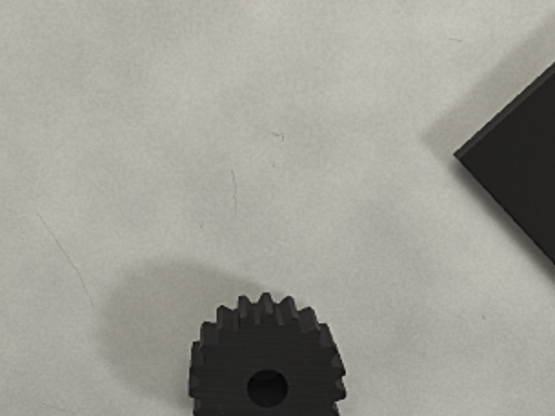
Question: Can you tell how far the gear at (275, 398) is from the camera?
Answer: 8.5 in.

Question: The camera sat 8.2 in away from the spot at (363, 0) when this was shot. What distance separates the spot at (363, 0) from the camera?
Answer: 8.2 in.

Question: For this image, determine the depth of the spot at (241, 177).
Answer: 8.5 in.

